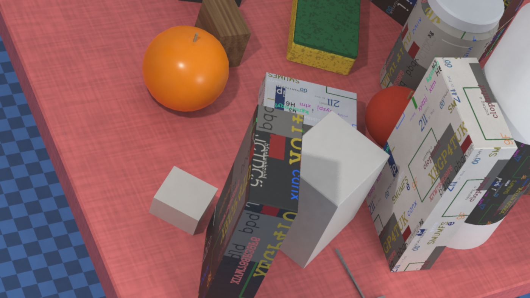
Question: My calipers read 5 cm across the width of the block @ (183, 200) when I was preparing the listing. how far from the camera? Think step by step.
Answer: True size ~ 5.0 cm (given)
Endpoints: (159, 187), (206, 212)
Apparent size = sqrt((206 - 159)**2 + (212 - 187)**2) = 53 px
Focal length ~ 1080 px
Depth = focal length * true size / apparent size = 1080 * 5.0 / 53 = 101.9 cm
